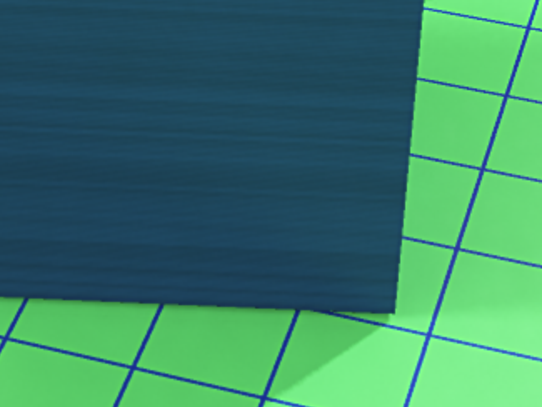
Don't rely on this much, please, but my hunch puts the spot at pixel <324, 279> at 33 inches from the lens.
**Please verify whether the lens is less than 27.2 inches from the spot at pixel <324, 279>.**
Yes.

